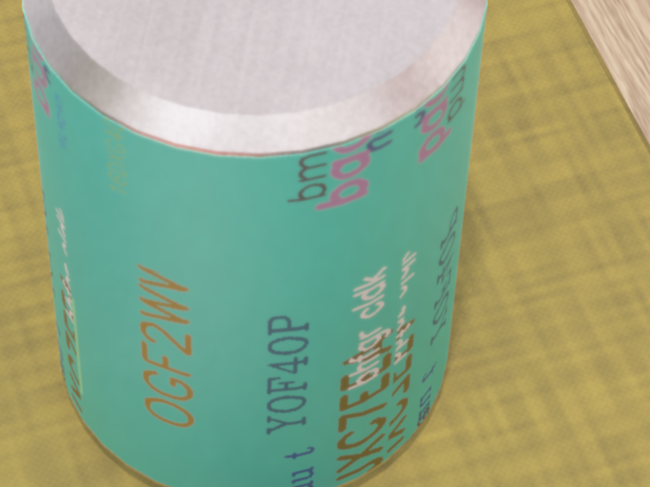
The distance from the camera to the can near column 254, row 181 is 0.383 m.
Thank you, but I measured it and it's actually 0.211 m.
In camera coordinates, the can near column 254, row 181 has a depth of 0.211 m.
